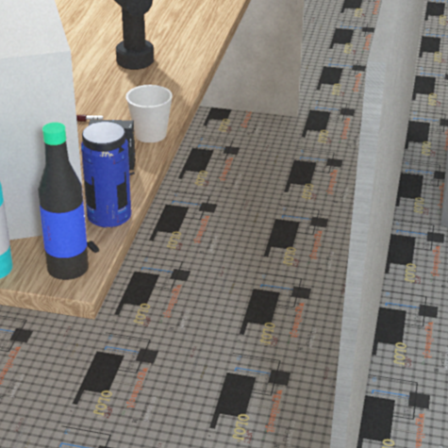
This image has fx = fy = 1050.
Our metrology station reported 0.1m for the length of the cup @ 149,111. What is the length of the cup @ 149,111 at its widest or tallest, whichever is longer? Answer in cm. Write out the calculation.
True size ≈ 10.0 cm (as stated)
So the length is 10.0 cm.
